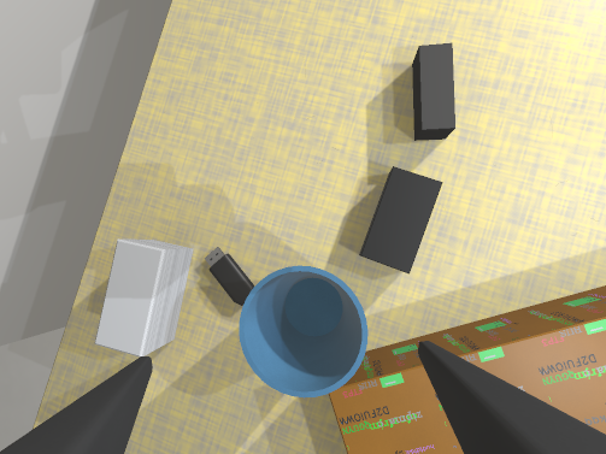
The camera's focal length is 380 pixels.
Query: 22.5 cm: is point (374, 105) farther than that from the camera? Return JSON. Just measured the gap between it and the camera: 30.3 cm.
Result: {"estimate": true}
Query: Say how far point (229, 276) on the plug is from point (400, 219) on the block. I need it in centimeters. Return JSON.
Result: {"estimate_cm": 13.5}
